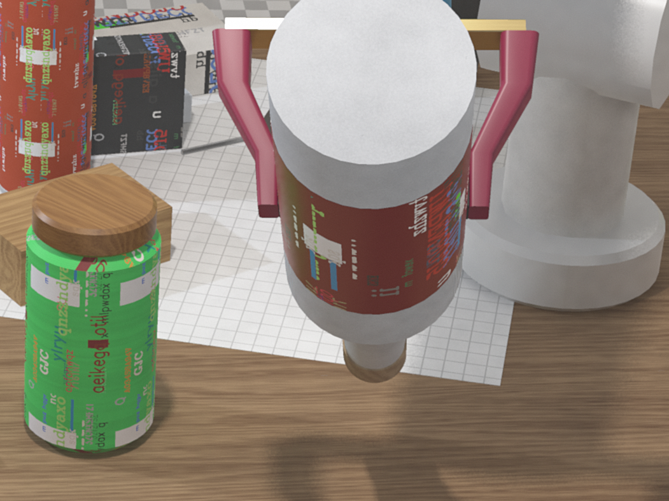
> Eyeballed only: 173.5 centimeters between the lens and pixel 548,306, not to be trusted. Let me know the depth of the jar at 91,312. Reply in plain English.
Seen from the camera, the jar at 91,312 lies at a depth of 116.9 centimeters.
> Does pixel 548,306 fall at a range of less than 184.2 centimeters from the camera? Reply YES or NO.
YES.
